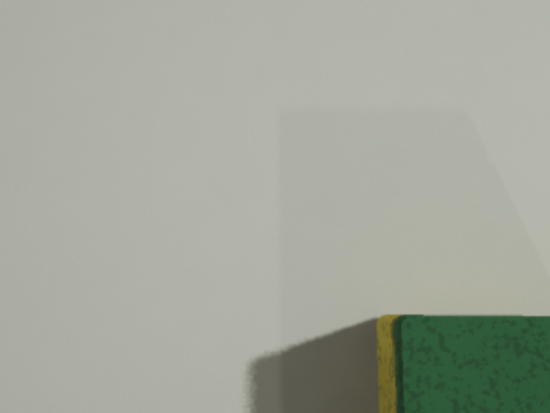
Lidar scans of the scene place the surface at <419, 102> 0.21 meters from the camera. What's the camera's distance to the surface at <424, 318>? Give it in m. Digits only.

0.18

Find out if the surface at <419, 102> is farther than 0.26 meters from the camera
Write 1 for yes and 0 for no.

0

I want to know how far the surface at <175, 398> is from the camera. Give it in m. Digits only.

0.19

